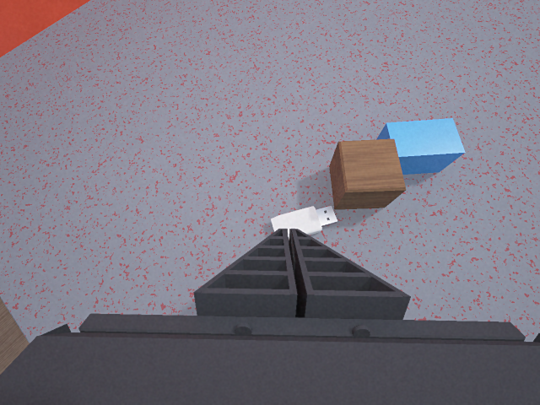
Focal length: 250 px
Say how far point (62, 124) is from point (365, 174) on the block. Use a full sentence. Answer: The vector from point (365, 174) on the block to point (62, 124) has a length of 25 cm.
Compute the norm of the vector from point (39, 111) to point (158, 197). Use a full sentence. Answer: Taking depth into account, point (39, 111) and point (158, 197) are 14.8 cm apart.
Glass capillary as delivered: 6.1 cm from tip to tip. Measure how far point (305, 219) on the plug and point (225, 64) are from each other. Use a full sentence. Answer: Measured point to point, point (305, 219) on the plug and point (225, 64) are 16.5 cm apart.
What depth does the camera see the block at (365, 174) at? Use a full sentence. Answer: Seen from the camera, the block at (365, 174) lies at a depth of 14.5 cm.
